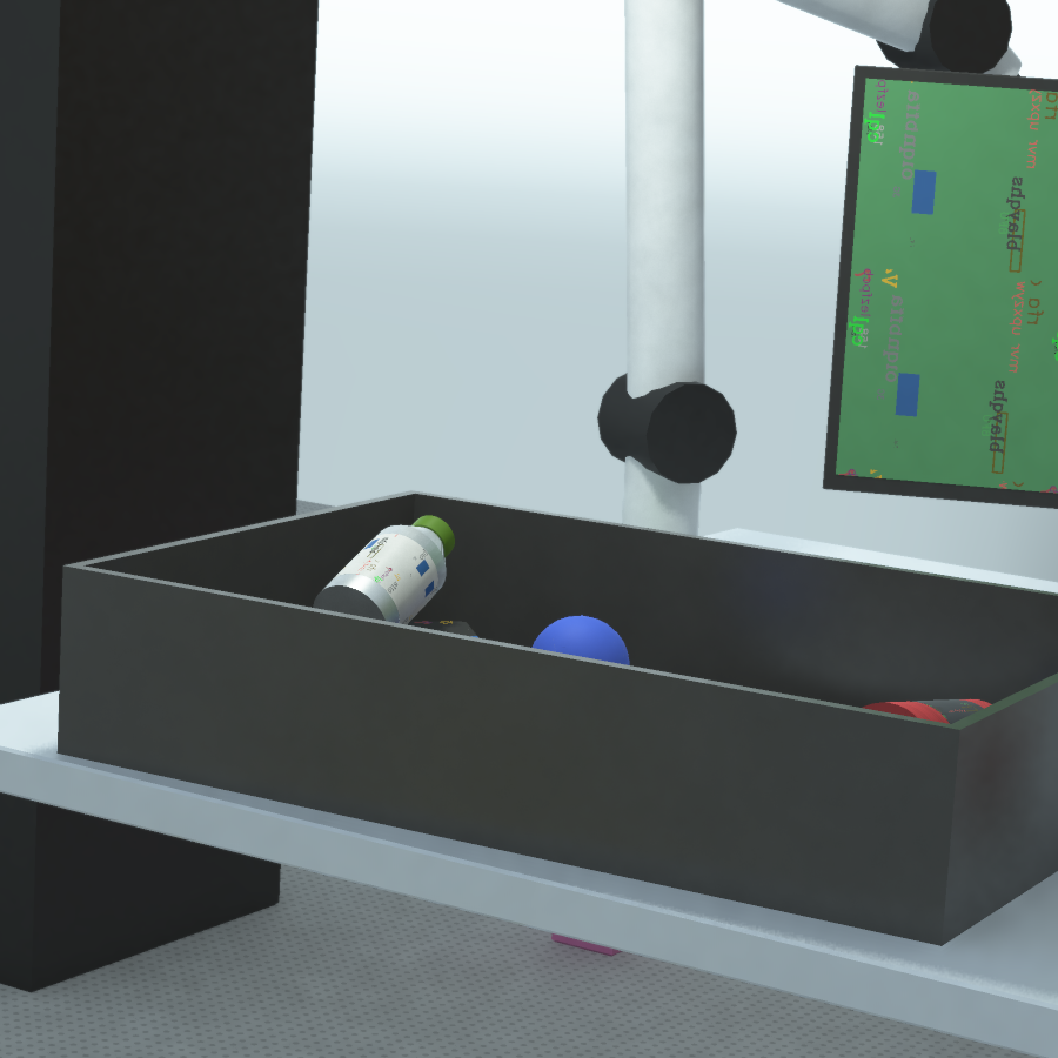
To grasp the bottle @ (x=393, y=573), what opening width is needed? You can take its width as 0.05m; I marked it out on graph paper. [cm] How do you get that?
Real size = 5.0 cm (your figure)
So the width is 5.0 cm.
